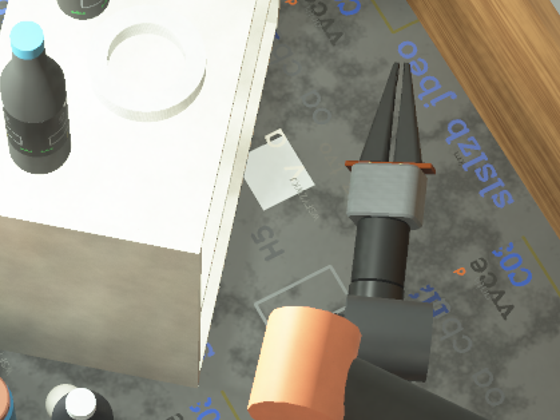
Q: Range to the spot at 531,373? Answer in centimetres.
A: 284 cm.
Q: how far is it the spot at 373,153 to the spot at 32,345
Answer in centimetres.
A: 42 cm.
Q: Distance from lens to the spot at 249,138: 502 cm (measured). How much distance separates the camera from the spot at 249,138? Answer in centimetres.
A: 502 cm.
